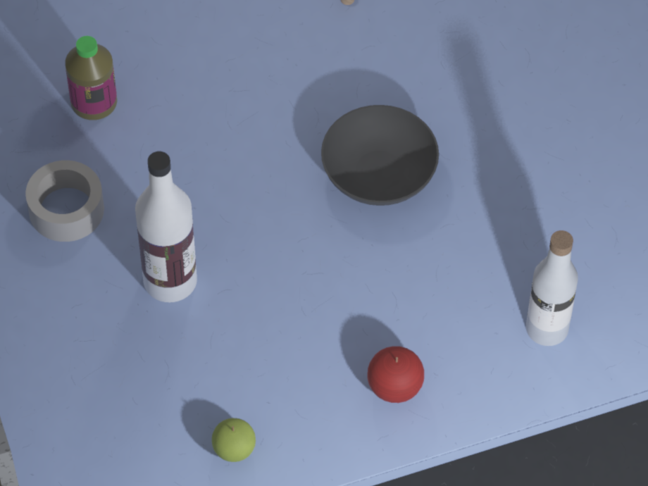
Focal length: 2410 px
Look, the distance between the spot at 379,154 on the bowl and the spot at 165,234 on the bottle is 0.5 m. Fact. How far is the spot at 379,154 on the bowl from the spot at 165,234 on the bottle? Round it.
0.5 m
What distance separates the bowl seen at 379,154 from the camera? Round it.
4.2 m
